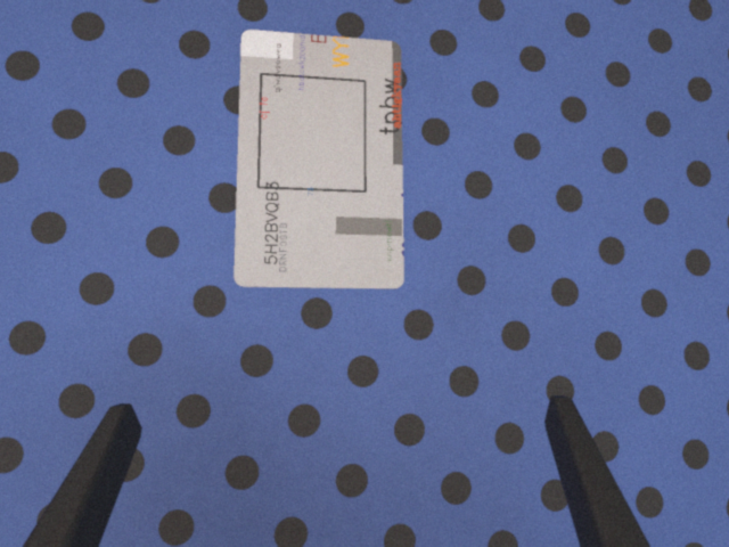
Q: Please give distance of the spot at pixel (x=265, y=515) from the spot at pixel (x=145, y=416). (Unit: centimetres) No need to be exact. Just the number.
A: 5
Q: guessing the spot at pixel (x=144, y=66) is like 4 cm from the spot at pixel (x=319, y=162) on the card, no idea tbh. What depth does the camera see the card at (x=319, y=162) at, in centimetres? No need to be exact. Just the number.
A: 19
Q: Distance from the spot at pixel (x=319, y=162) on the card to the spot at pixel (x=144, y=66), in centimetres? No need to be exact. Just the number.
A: 6
